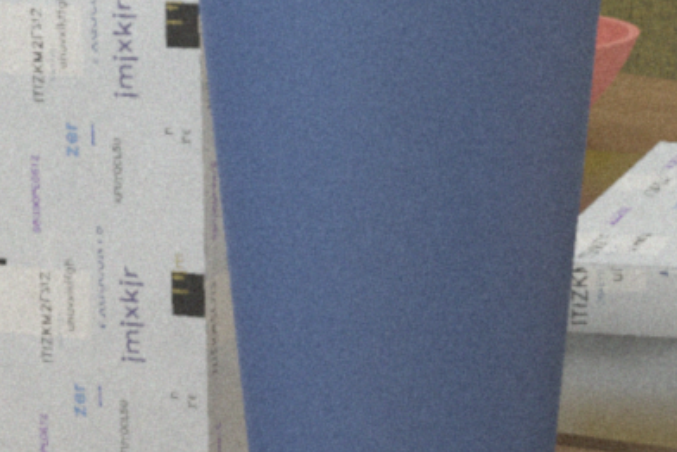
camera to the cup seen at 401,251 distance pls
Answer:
17.8 inches
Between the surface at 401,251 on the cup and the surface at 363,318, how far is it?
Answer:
0.5 inches
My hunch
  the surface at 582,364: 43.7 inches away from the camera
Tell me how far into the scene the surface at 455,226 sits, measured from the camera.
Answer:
17.8 inches
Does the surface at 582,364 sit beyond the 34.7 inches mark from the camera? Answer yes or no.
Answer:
no
